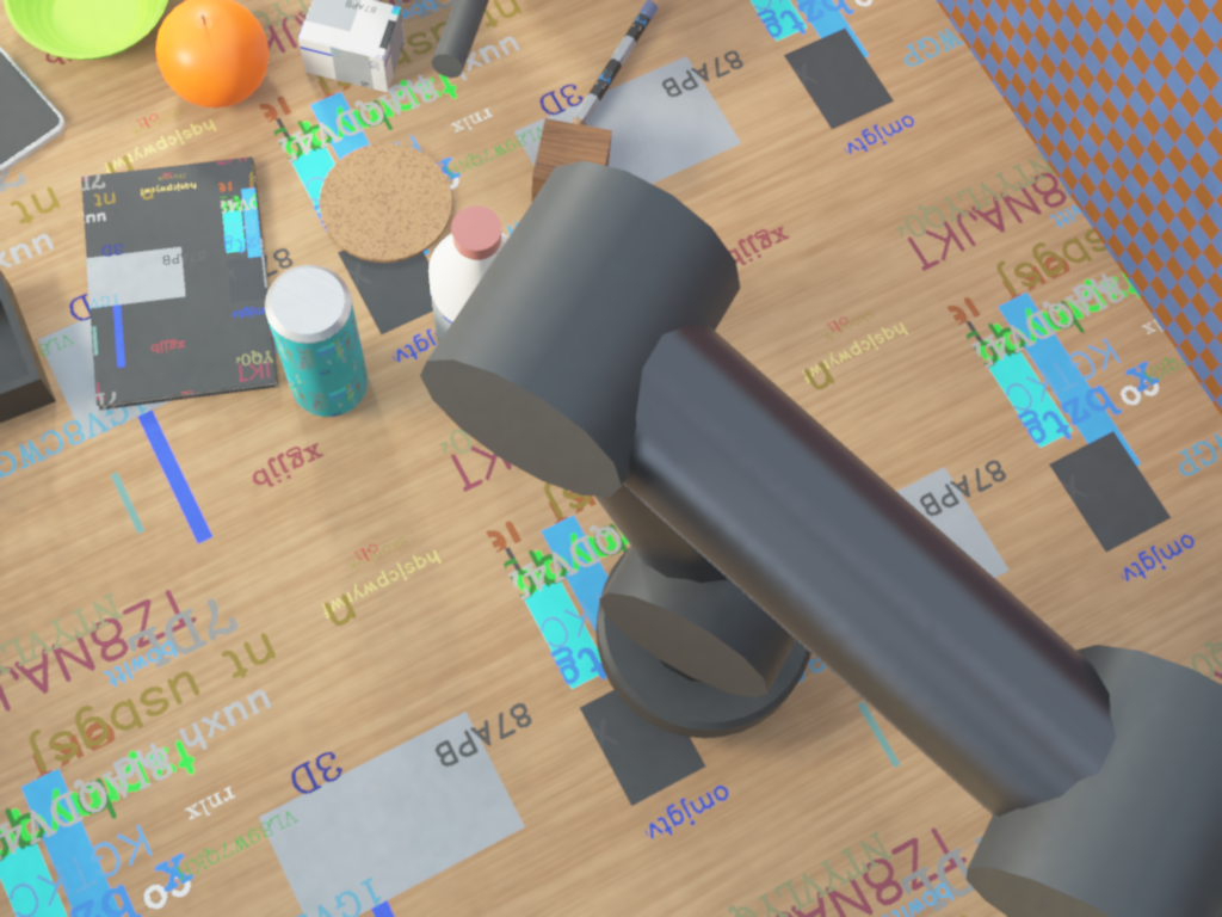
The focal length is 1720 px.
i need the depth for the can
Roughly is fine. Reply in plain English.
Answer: The camera sees the can at a depth of 106 centimeters.
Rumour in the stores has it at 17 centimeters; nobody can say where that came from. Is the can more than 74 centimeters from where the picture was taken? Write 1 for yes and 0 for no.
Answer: 1
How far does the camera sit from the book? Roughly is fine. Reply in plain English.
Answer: The camera is separated from the book by 120 centimeters.
